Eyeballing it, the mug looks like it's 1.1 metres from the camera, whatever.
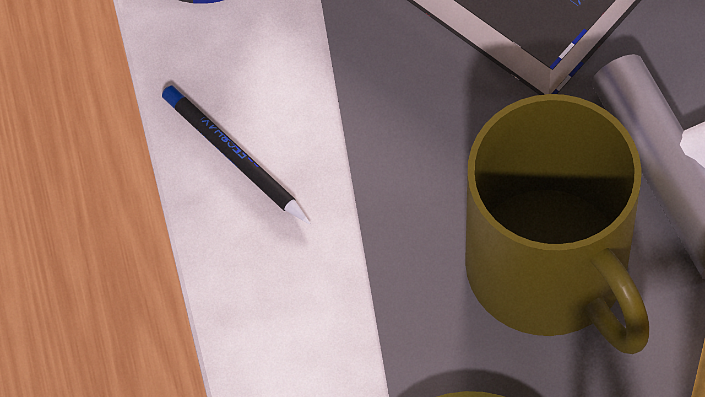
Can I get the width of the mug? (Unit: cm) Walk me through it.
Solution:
Distance from the camera: about 120.5 cm
Edge pixels: (466, 230), (634, 221)
Size in the image = sqrt((634 - 466)^2 + (230 - 221)^2) = 168 px
Focal length: about 2750 px
Real size = distance from the camera * size in the image / focal length = 120.5 * 168 / 2750 = 7.4 cm
